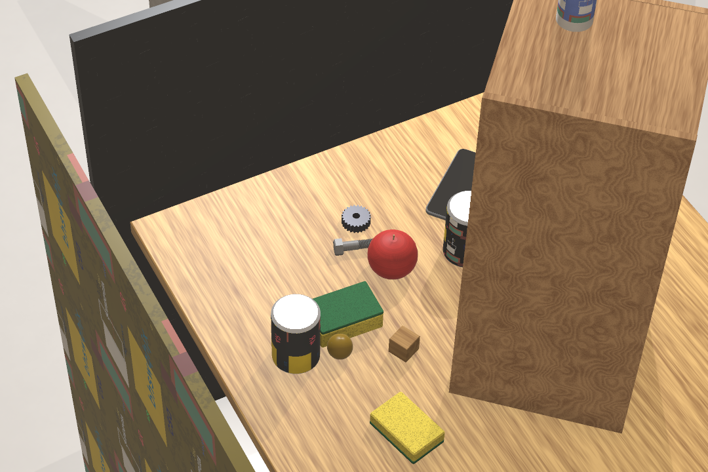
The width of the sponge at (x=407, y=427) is 0.07 m.
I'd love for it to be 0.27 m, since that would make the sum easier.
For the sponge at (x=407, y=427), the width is 0.07 m.
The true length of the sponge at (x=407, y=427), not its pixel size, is 0.1 m.
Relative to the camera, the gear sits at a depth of 2.73 m.
